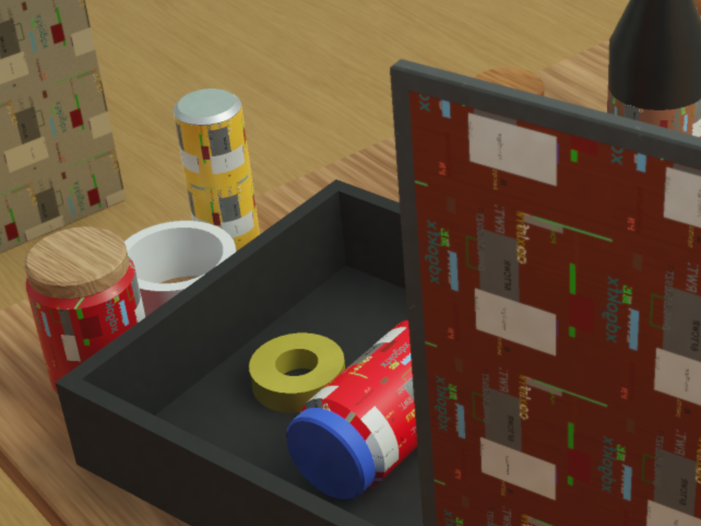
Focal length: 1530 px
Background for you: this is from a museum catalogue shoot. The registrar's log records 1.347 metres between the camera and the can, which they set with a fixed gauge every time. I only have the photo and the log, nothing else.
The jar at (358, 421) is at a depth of 1.116 metres.
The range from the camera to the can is 1.347 metres.
